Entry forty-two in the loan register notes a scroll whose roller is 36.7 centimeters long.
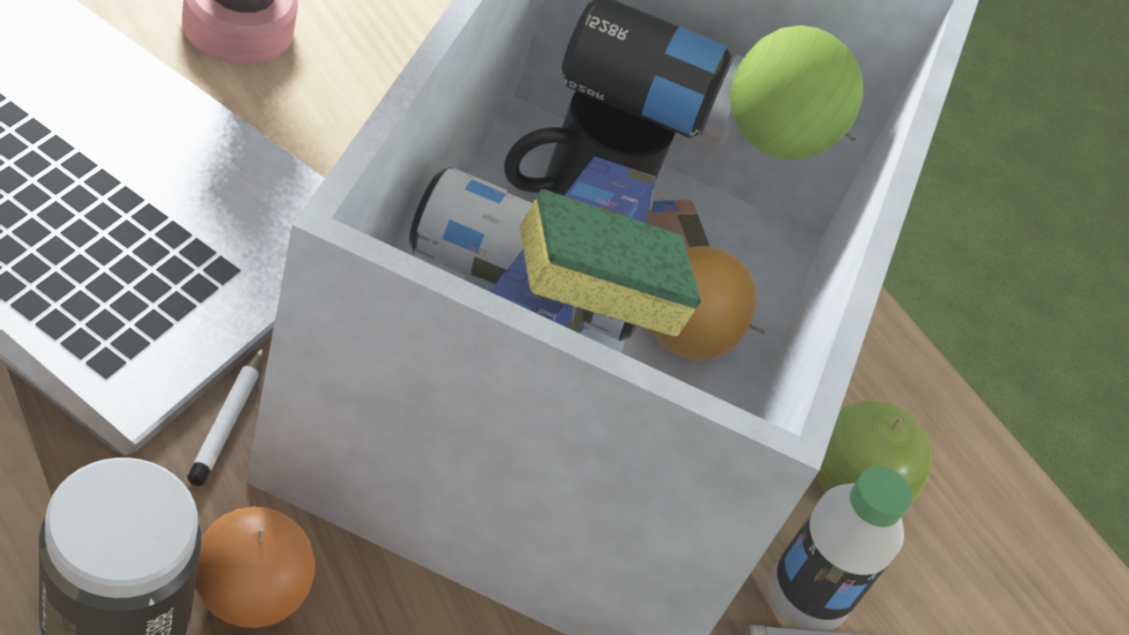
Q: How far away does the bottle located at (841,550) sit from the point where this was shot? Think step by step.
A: Actual size ≈ 4.9 cm
Edge pixels: (806, 519), (879, 574)
Size in pixels = sqrt((879 - 806)^2 + (574 - 519)^2) = 91 px
Focal length ≈ 1650 px
Distance = focal length * actual size / size in pixels = 1650 * 4.9 / 91 = 88.8 cm
